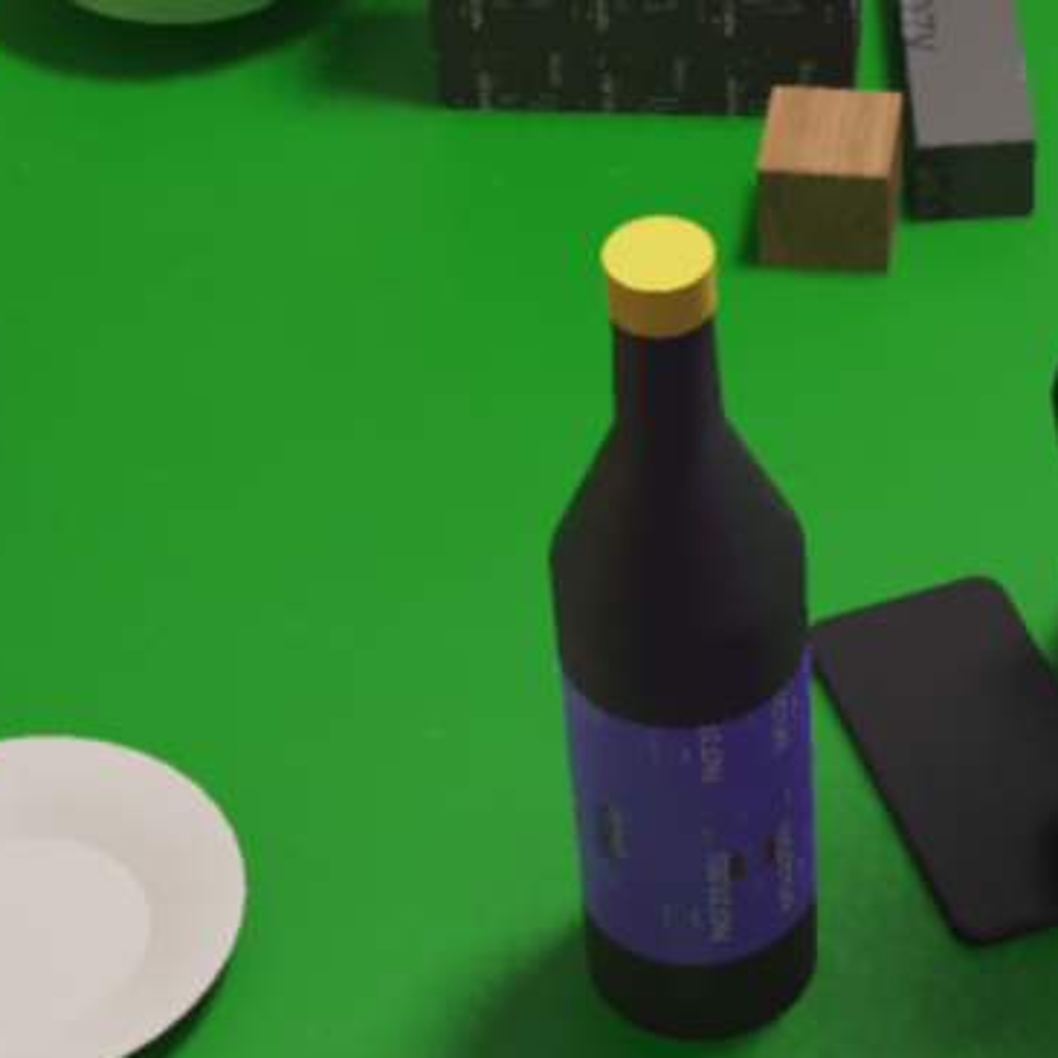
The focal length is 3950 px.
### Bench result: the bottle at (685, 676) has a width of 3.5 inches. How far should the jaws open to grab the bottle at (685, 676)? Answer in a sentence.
It's 3.5 inches.

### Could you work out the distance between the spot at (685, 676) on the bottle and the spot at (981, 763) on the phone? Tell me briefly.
Straight line: 10.4 inches.

